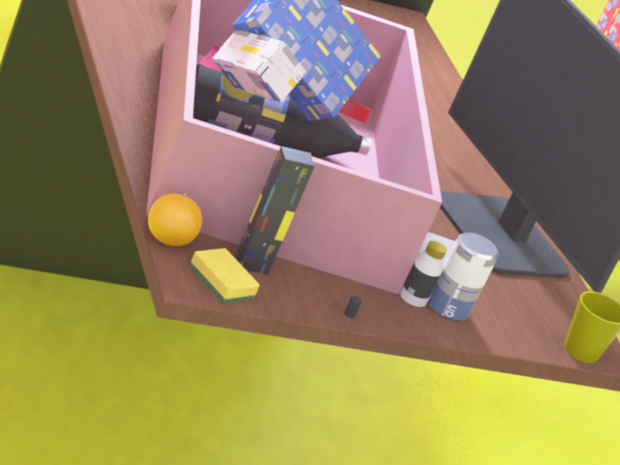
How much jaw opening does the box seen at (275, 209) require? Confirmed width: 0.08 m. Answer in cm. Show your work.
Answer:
Physical size: about 8.0 cm (from the question)
Answer: 8.0 cm
